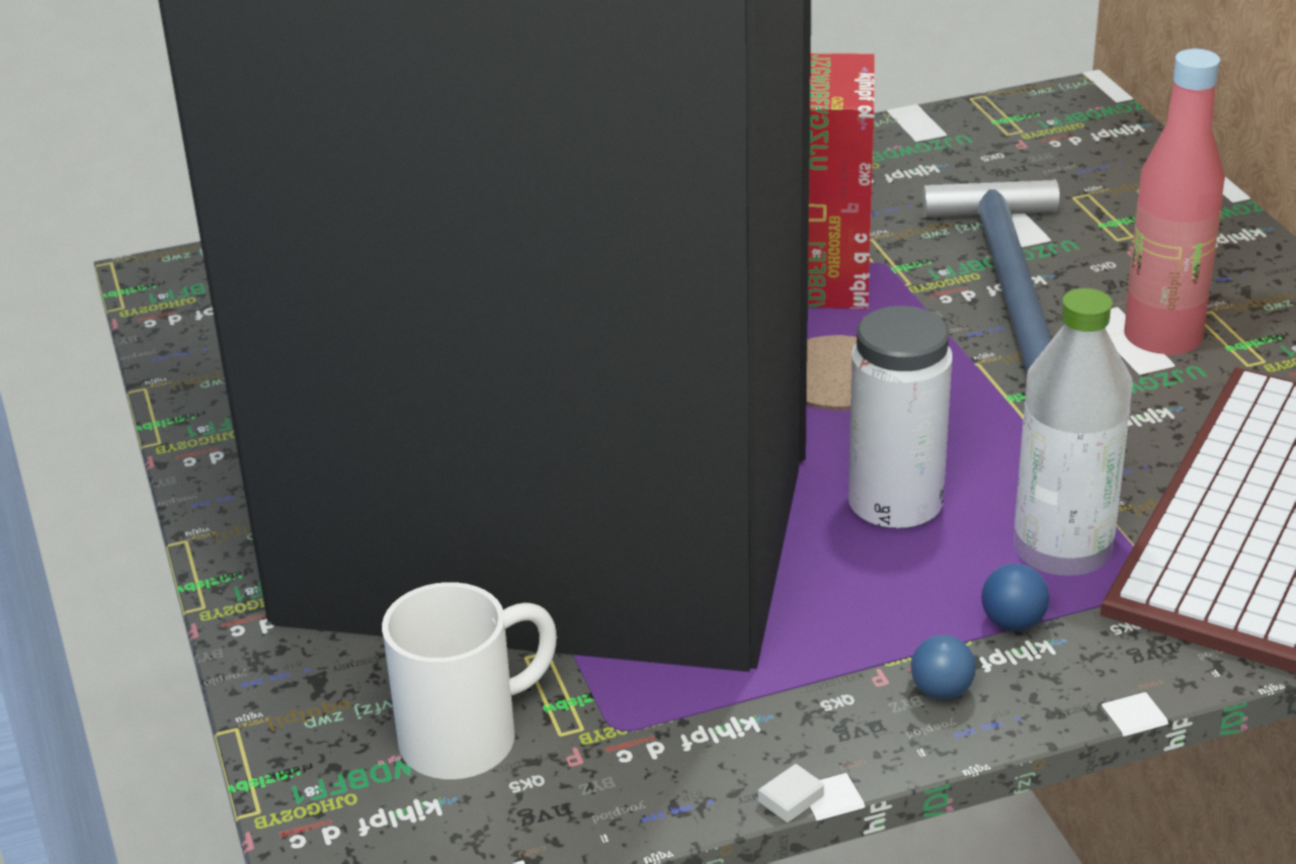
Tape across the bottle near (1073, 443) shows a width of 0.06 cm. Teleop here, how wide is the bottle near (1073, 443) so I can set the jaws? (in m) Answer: Roughly 0.06 m. The 0.06 cm figure must have the wrong number or unit.
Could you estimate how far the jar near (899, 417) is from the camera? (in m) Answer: 1.41 m or so.
